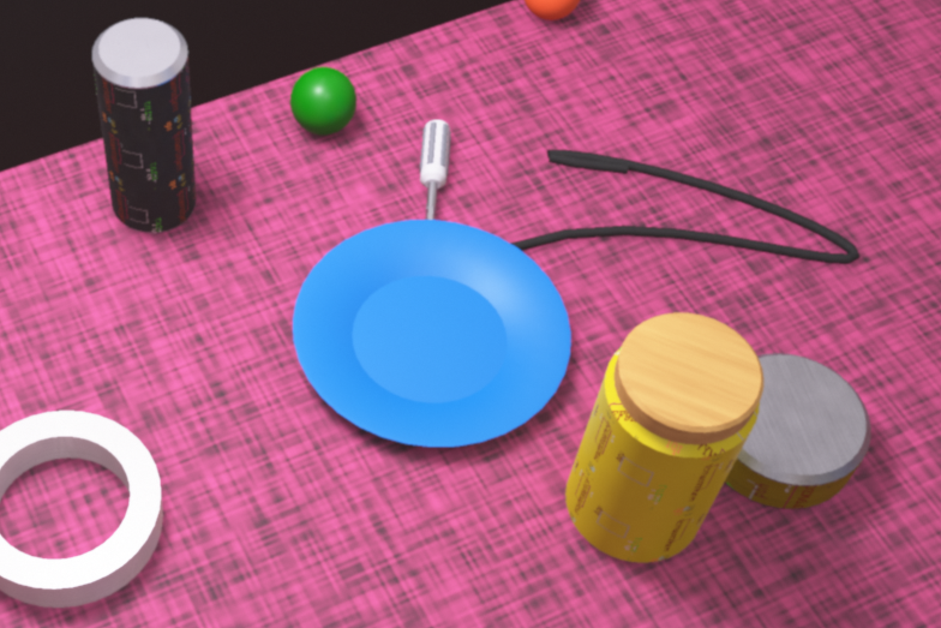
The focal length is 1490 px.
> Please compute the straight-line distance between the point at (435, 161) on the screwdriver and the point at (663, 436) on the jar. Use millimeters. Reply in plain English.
Looks like 298 millimetres.
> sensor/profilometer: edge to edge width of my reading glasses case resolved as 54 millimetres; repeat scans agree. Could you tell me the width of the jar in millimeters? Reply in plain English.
71 millimetres
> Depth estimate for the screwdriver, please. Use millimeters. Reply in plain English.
The depth is 934 millimetres.
